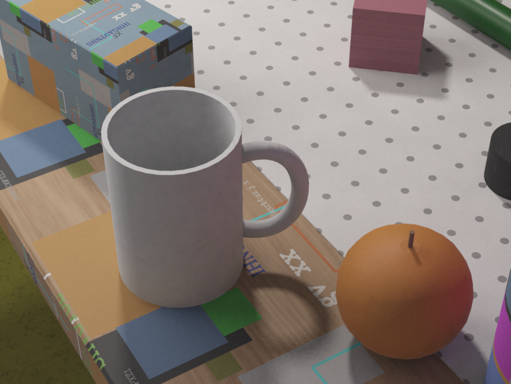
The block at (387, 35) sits 716 millimetres from the camera.
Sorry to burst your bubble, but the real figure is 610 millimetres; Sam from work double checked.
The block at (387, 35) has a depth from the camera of 610 millimetres.
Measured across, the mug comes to 91 millimetres.
